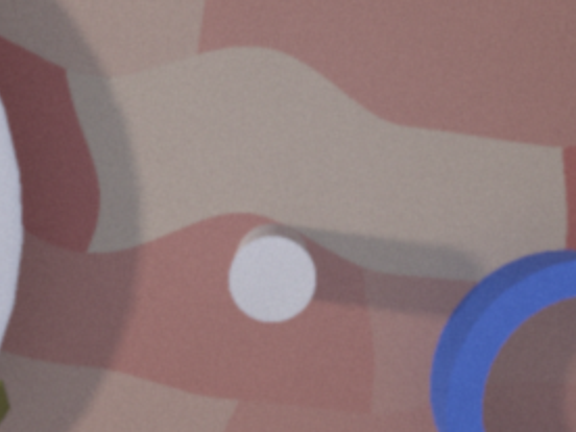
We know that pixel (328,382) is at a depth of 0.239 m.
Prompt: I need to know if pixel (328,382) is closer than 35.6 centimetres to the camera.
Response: yes

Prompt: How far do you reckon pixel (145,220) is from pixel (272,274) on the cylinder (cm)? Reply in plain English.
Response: It comes to 6 centimetres.

